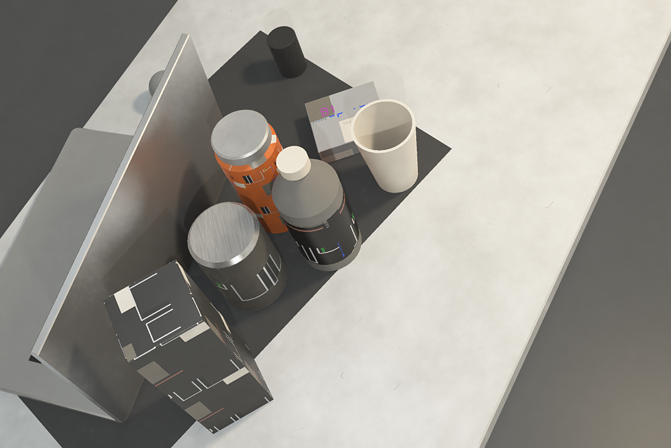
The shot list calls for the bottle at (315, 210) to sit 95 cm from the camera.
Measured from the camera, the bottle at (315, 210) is 80.9 cm away.
